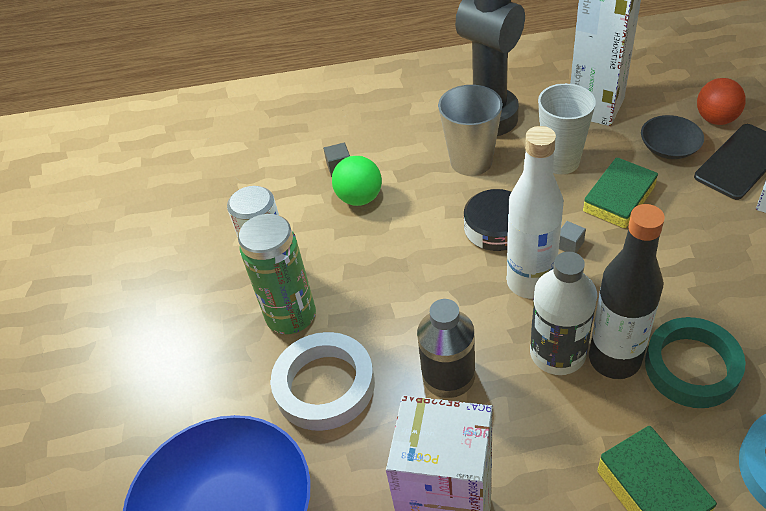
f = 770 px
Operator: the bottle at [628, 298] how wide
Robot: ~0.058 meters
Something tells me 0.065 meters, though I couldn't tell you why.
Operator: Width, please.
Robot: ~0.058 meters
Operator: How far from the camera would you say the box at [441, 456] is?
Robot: ~0.598 meters
